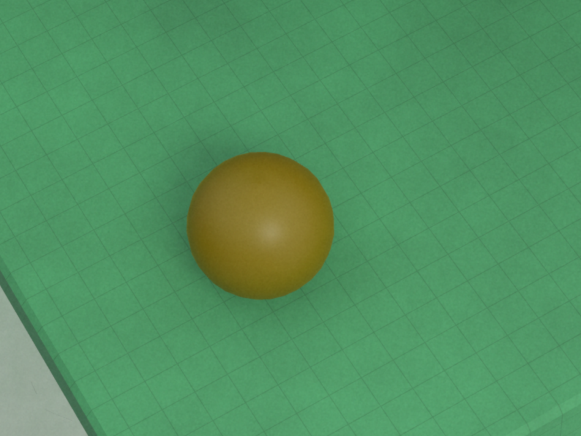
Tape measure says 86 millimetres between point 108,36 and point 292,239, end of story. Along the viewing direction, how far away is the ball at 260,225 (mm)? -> 401 millimetres
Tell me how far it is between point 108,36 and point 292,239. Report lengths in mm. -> 86 millimetres
